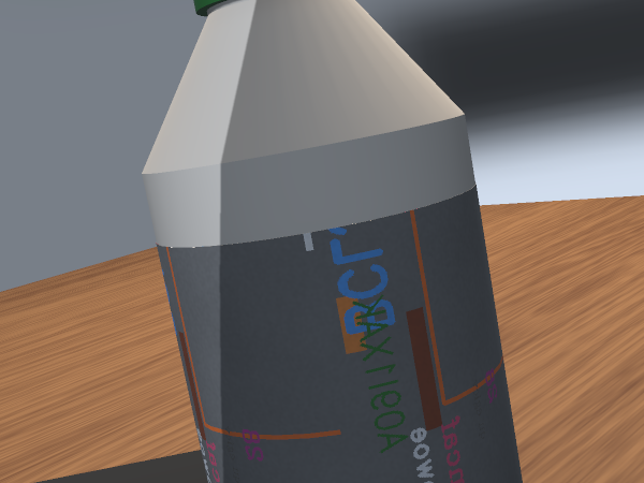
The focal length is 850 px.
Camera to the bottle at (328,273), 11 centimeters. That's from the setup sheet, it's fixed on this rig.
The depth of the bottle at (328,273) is 11 centimeters.
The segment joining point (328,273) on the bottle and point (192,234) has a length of 2 centimeters.
